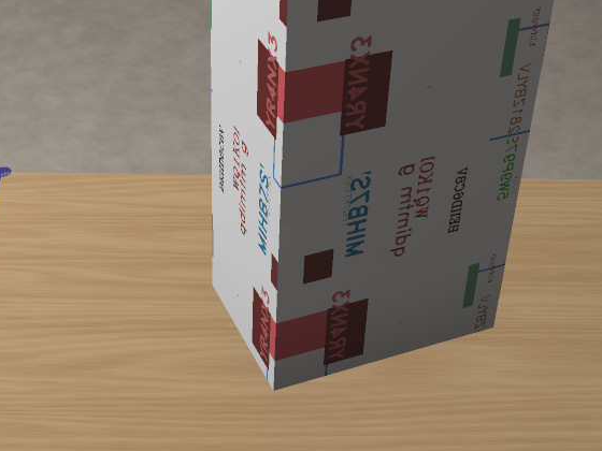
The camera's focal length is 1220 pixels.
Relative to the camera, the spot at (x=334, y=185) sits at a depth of 41.3 centimetres.
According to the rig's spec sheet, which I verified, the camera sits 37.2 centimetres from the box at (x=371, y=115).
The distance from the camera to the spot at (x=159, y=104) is 250.2 centimetres.
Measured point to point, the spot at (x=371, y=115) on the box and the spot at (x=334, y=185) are 2.6 centimetres apart.
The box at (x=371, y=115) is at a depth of 37.2 centimetres.
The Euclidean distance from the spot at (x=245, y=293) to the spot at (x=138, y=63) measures 224.9 centimetres.
